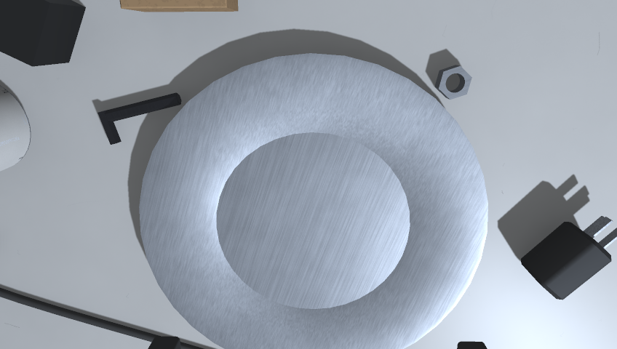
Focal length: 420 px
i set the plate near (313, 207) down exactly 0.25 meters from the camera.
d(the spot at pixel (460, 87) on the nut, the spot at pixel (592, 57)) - 0.07 meters
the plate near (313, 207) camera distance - 0.25 meters
